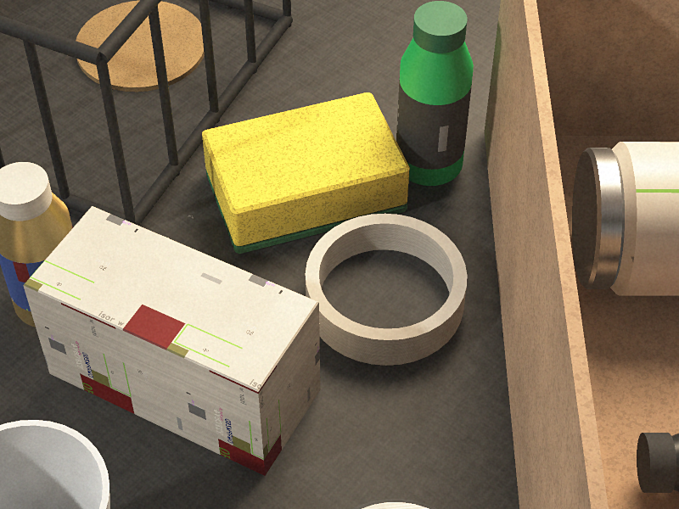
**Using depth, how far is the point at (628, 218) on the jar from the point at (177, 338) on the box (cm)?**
Roughly 24.7 centimetres

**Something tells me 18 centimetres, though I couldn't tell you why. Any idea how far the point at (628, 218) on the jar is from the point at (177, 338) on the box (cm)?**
Roughly 24.7 centimetres

